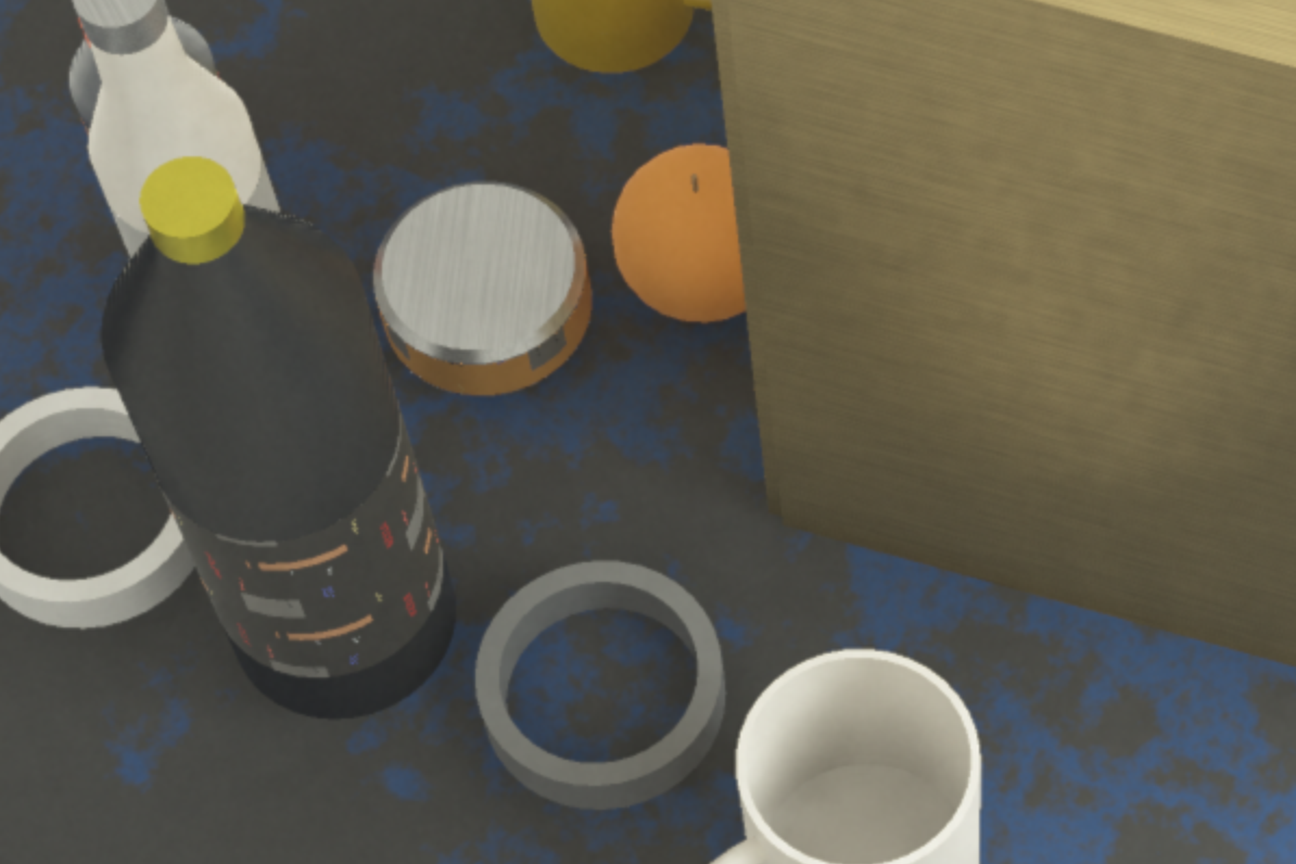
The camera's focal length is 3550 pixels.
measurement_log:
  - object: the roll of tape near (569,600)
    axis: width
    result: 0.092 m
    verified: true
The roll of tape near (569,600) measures 0.092 m across.
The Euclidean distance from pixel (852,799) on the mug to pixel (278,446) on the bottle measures 0.287 m.
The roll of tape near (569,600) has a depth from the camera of 1.38 m.
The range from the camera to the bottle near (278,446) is 1.175 m.
